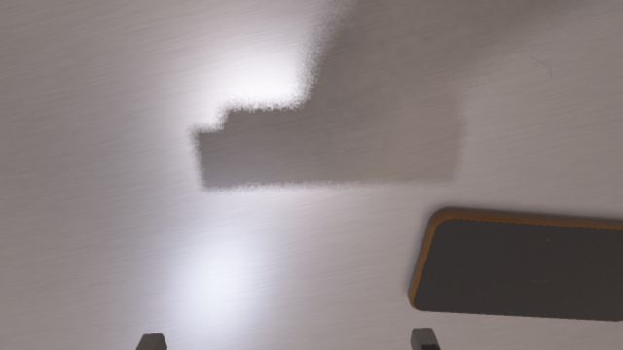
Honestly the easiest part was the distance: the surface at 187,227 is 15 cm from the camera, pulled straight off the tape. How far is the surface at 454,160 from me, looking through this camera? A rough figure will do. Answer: The depth is 14 cm.
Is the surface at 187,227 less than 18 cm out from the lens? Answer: yep
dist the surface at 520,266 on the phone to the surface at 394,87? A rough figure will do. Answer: 11 cm
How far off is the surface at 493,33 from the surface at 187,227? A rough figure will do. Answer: It comes to 14 cm.
